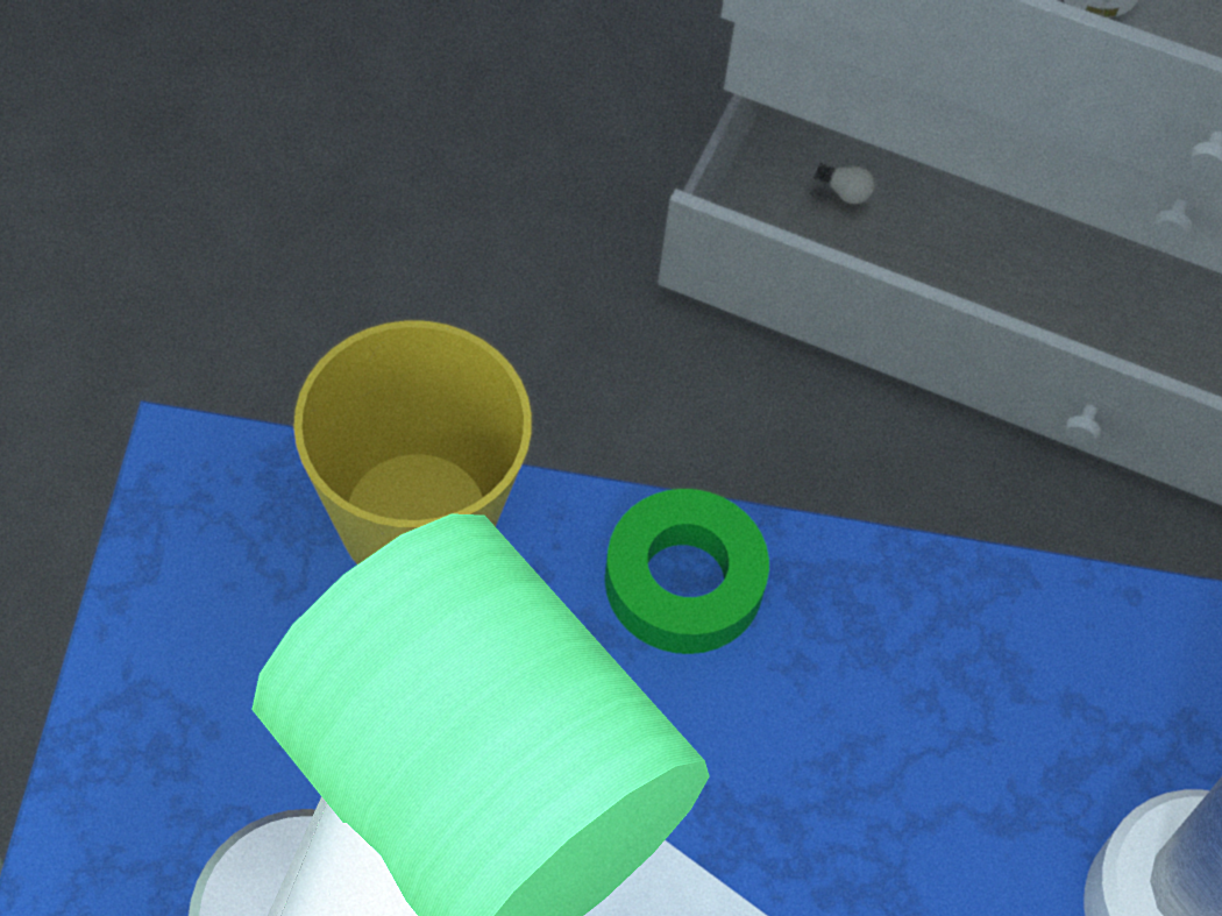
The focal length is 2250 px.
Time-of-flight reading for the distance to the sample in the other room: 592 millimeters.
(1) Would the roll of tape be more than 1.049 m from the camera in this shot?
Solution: no
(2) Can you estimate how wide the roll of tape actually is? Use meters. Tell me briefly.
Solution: Probably around 0.062 m.
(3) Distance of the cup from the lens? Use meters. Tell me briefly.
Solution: Roughly 0.908 m from the viewpoint.
